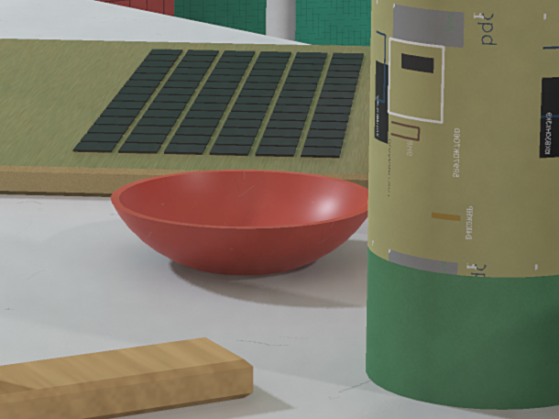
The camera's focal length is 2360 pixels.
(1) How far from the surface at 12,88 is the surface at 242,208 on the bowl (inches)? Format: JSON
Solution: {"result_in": 10.6}
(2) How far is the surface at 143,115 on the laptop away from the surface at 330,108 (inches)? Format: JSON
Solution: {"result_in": 3.4}
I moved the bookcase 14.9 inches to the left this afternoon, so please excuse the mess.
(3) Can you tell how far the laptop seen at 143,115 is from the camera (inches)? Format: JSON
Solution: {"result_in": 41.7}
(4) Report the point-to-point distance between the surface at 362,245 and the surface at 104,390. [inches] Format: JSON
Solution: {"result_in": 8.9}
